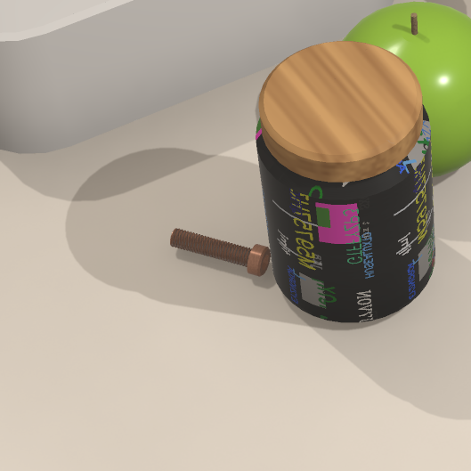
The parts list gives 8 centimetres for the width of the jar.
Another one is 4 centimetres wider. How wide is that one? 12 centimetres.
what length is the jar Approx. 14 centimetres.
